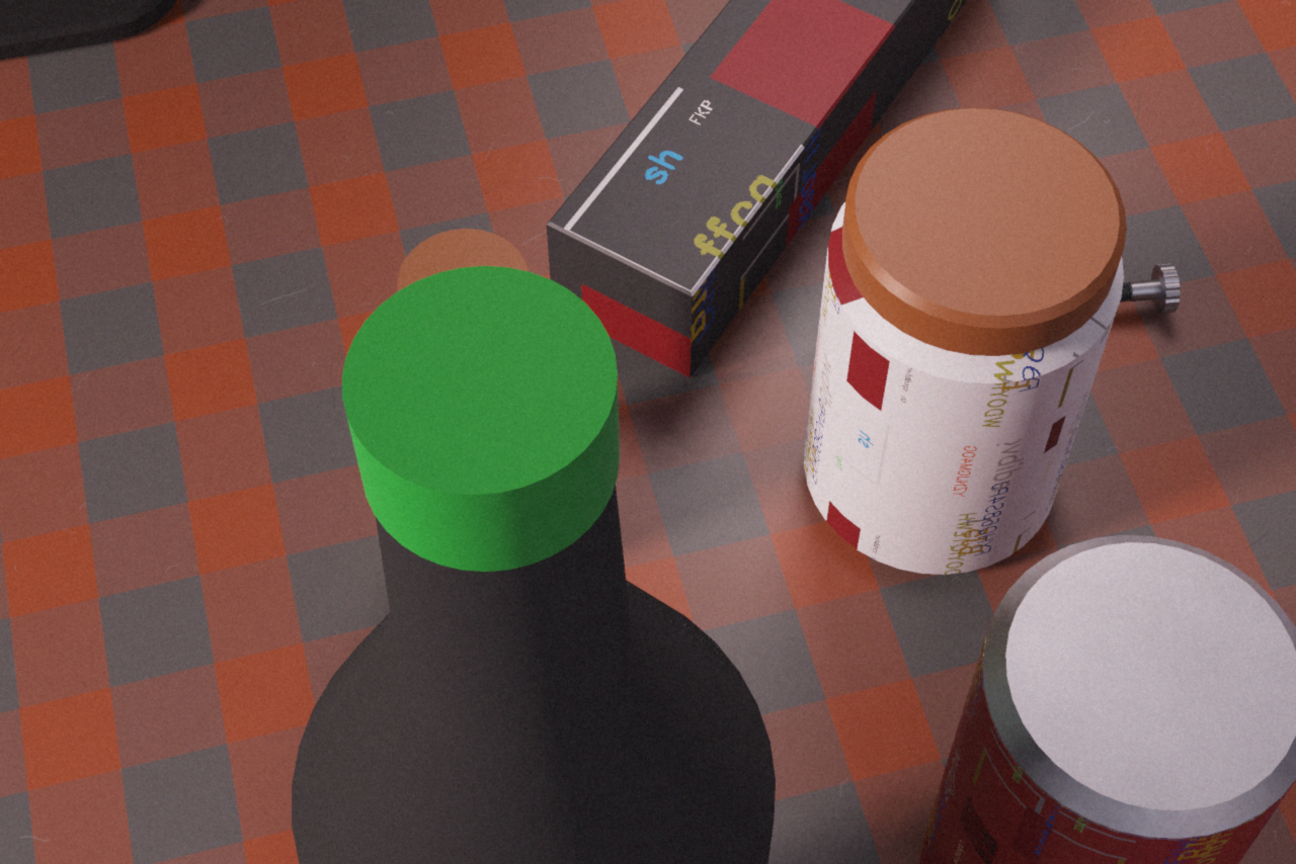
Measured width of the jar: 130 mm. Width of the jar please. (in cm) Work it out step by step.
Real size = 13.0 cm (from the question)
No estimate is needed, so the answer is 13.0 cm.
